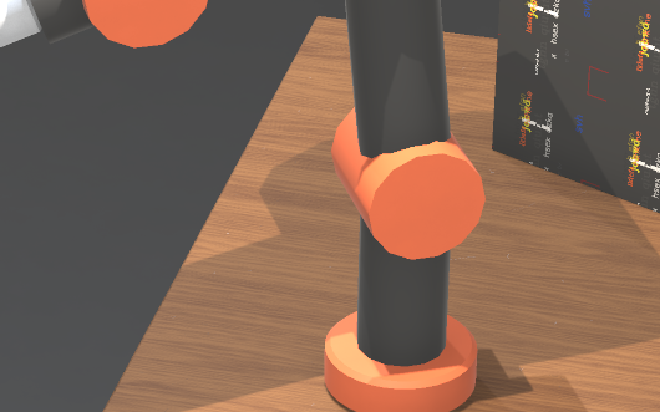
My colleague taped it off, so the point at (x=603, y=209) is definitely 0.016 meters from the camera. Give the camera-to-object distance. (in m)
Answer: I think there's been a mix-up: it looks like 2.58 meters, not 0.016 meters.
